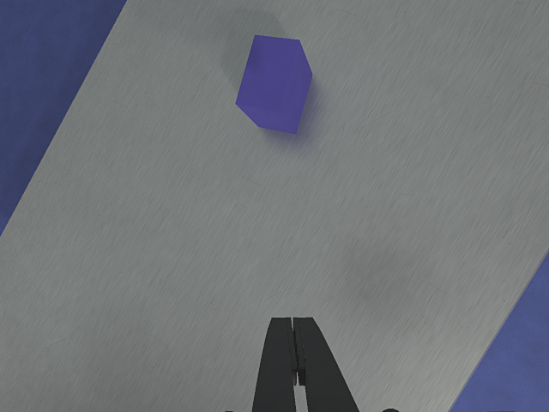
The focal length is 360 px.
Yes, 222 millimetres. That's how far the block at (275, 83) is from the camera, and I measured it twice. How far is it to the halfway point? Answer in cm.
11.1 centimetres
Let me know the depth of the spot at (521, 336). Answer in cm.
roughly 59.7 centimetres
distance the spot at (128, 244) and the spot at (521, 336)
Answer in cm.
roughly 64.3 centimetres
